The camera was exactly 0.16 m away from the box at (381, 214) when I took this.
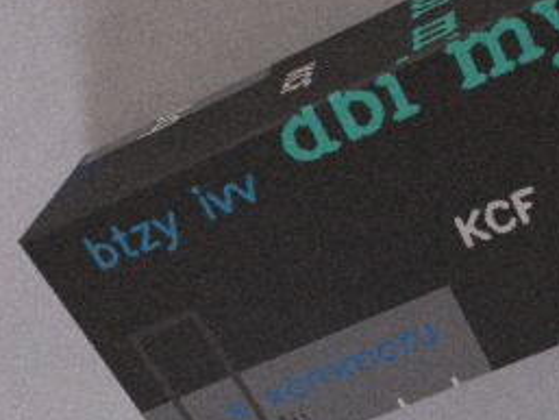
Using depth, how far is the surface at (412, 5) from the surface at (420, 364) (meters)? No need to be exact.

0.06

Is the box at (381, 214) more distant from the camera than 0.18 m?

No.

